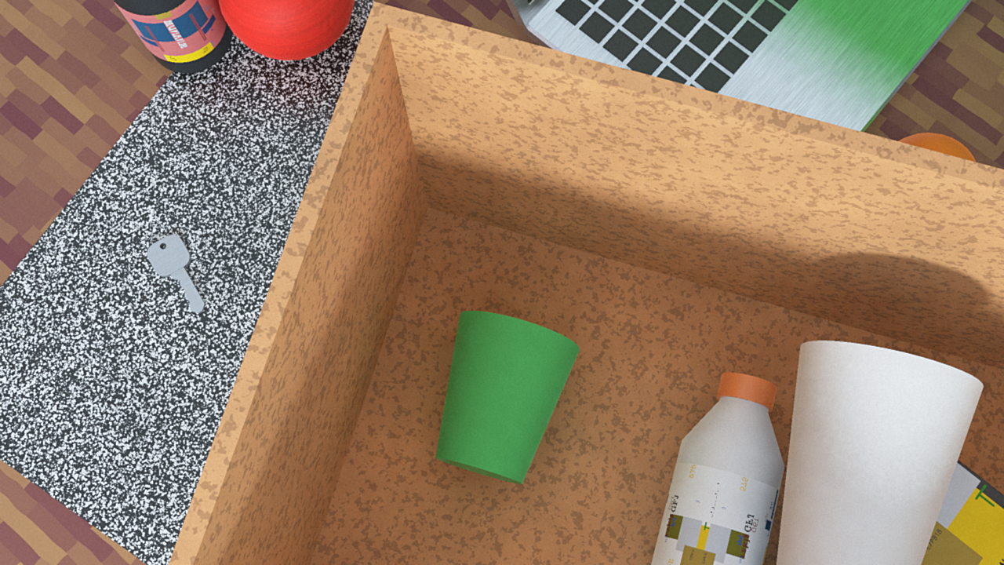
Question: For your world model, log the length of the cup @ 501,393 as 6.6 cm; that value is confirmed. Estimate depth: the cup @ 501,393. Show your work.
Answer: Actual span: about 6.6 cm (your figure)
Edges: (479, 473), (523, 320)
Span in pixels = sqrt((523 - 479)^2 + (473 - 320)^2) = 159 px
Focal length: about 980 px
Distance = focal length * actual span / span in pixels = 980 * 6.6 / 159 = 40.7 cm
